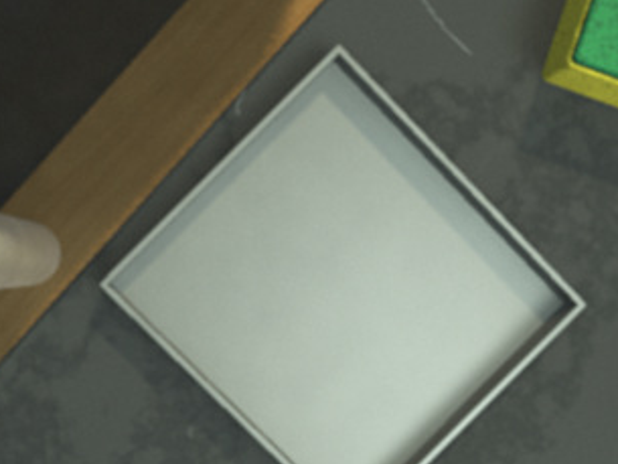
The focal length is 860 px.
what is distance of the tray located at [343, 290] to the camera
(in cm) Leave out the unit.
36.3

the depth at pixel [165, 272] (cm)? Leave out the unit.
35.5

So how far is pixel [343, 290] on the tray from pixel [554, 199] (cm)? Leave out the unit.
10

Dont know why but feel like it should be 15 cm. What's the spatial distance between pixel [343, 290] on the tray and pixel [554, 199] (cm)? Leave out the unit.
10

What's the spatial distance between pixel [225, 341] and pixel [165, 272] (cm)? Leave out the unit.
3.8

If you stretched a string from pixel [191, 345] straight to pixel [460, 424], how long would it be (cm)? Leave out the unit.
11.6

